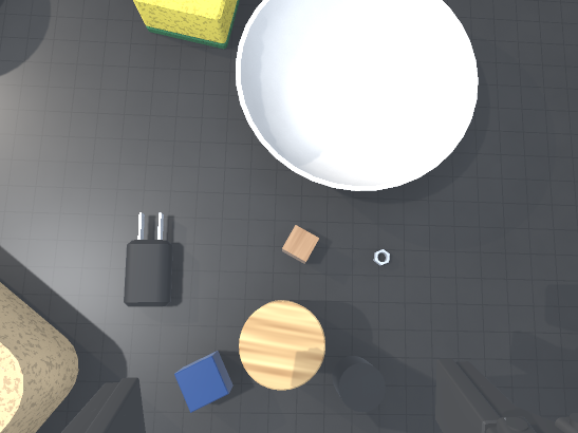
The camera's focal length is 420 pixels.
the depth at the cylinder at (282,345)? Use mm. 221 millimeters.
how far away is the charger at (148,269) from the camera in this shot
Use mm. 272 millimeters.
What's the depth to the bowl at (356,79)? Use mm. 312 millimeters.
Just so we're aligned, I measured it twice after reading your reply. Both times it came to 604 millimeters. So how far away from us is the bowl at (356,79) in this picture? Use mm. 604 millimeters.
